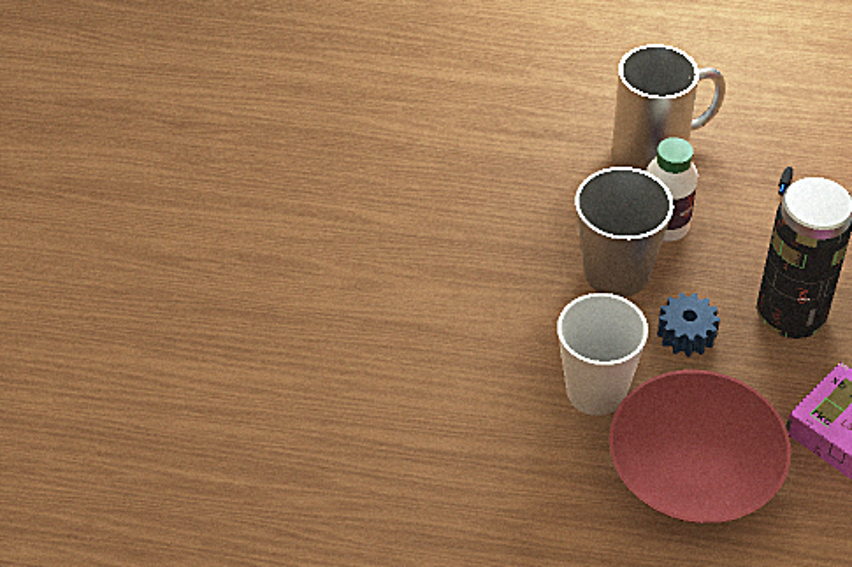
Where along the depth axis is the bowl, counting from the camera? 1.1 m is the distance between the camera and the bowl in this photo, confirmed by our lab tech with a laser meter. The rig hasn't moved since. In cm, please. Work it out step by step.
Depth: about 110.0 cm (from the question)
No estimate is needed, so the answer is 110.0 cm.
